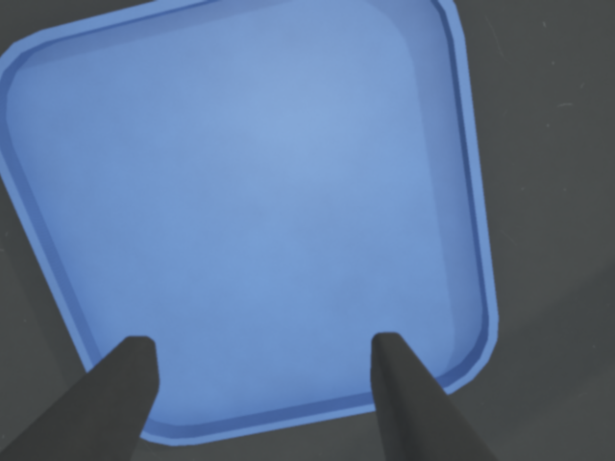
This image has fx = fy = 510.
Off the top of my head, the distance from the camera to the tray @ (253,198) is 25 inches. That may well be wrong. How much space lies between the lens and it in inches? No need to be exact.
12 inches
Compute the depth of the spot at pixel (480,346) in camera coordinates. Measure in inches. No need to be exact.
12 inches
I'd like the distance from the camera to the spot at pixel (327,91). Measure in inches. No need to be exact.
11 inches
